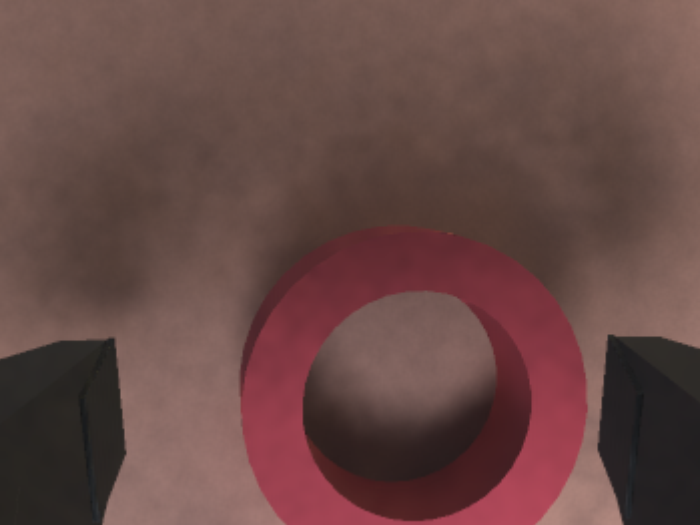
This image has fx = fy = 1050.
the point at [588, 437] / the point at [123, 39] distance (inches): 3.7
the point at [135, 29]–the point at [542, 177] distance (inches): 2.6
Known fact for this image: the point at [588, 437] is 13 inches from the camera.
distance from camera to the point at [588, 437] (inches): 13
